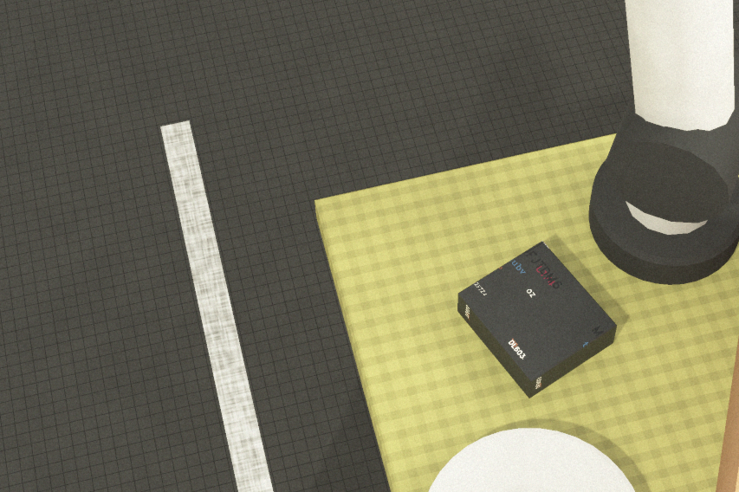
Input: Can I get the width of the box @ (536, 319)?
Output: About 8 cm across.
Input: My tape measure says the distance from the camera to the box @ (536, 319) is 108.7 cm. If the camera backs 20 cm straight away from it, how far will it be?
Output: It works out to 128.7 cm.
